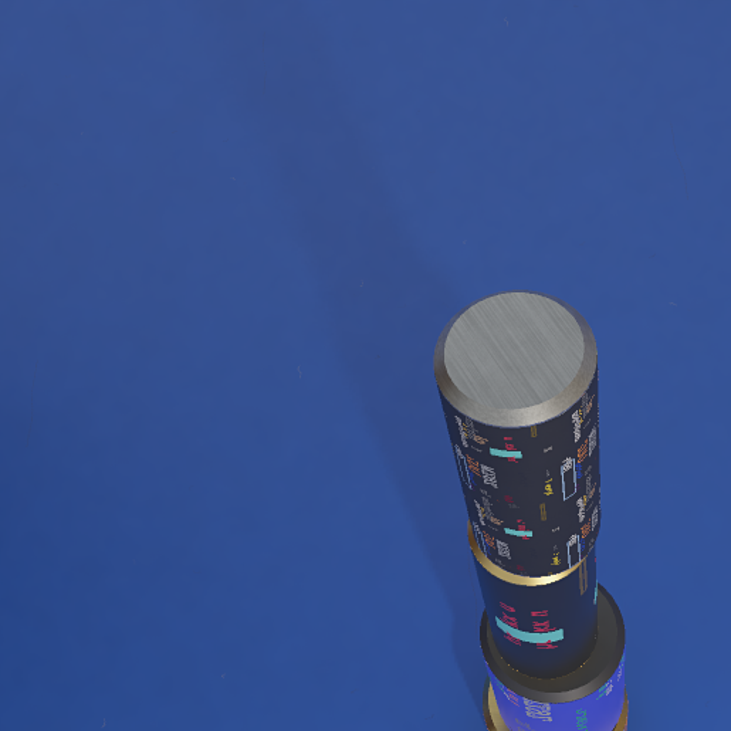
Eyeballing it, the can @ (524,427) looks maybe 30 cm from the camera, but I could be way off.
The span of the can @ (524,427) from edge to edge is 5 cm.
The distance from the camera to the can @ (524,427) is 37.9 cm.
